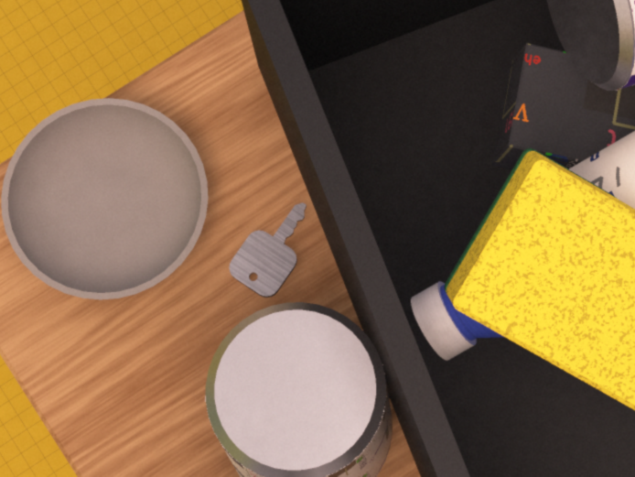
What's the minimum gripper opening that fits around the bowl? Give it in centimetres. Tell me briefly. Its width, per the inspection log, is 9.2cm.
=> Based on your figure, 9.2cm.
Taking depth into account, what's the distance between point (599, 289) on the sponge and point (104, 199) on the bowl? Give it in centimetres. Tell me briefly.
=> I get 28.6cm.
